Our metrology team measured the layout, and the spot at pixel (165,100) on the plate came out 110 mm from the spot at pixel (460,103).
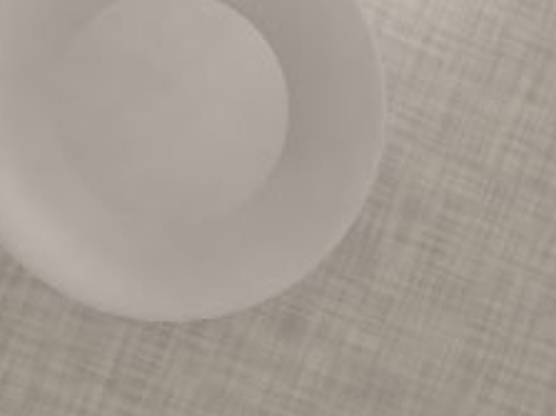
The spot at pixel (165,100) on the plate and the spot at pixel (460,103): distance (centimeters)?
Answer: 11 cm
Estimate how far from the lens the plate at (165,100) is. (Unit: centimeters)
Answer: about 29.5 cm
